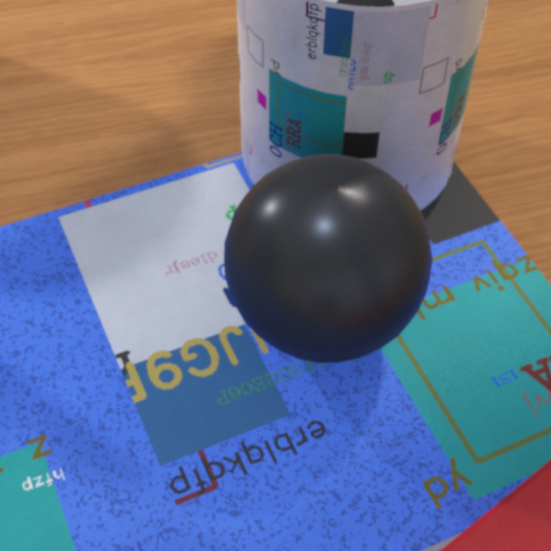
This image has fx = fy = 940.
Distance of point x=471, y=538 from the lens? 265 mm
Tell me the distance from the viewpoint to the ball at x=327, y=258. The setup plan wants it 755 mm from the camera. 270 mm
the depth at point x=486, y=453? 298 mm
